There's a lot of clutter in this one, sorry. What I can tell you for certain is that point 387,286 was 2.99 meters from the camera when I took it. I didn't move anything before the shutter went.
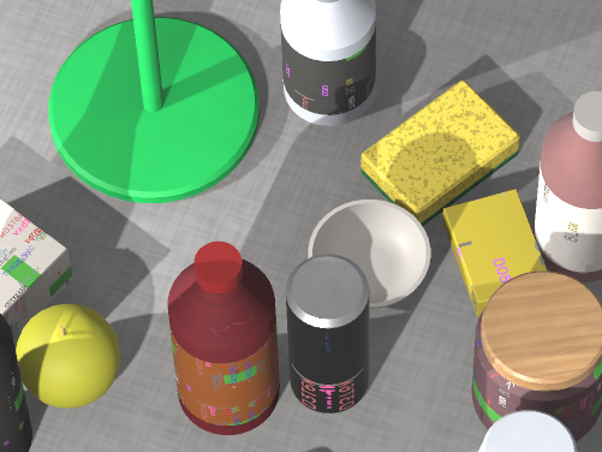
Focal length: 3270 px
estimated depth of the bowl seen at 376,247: 3.01 meters
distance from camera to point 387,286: 2.99 meters
